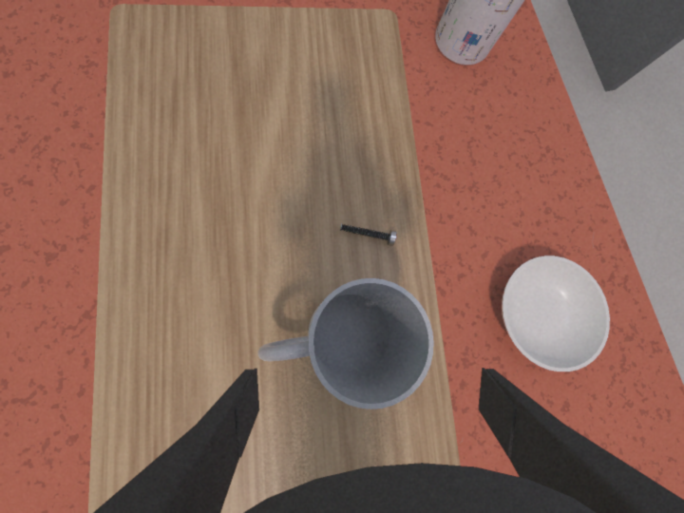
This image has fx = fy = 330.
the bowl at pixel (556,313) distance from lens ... 0.325 meters
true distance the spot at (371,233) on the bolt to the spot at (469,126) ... 0.172 meters
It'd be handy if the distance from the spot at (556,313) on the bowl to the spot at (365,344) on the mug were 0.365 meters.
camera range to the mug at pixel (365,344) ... 0.298 meters
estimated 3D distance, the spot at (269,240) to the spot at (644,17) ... 1.433 meters
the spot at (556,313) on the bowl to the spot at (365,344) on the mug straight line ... 0.196 meters
